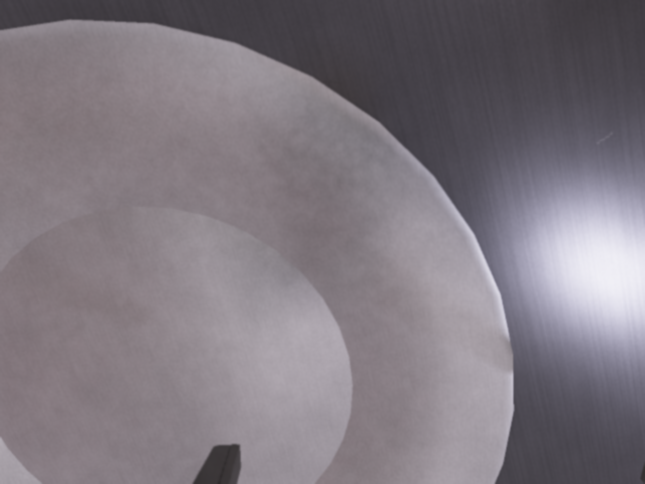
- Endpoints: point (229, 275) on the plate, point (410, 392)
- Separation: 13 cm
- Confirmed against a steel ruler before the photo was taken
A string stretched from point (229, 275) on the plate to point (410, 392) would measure 13 cm.
